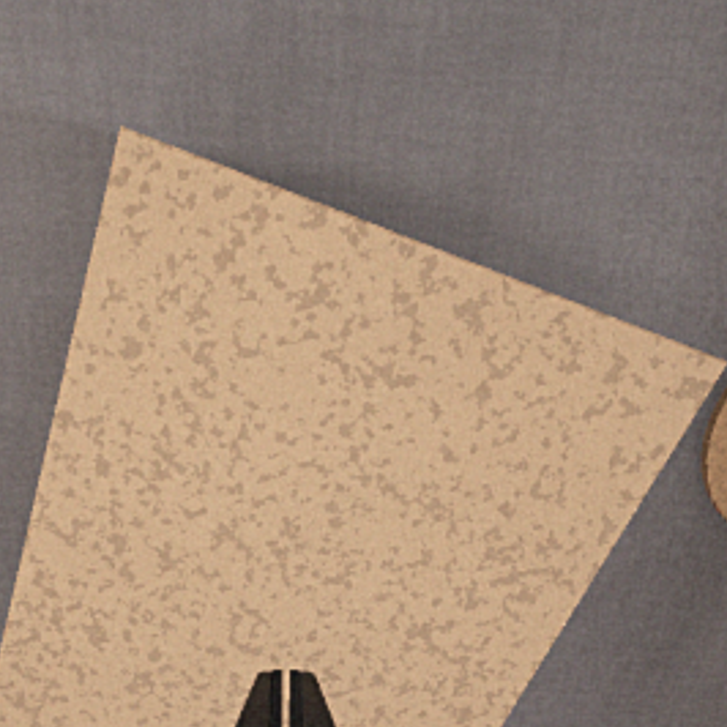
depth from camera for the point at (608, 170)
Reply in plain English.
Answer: The distance from the camera to the point at (608, 170) is 25.1cm.
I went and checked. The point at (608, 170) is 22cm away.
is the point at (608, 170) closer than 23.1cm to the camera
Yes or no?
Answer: yes
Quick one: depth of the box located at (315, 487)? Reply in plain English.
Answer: The box located at (315, 487) has a depth from the camera of 16.7cm.
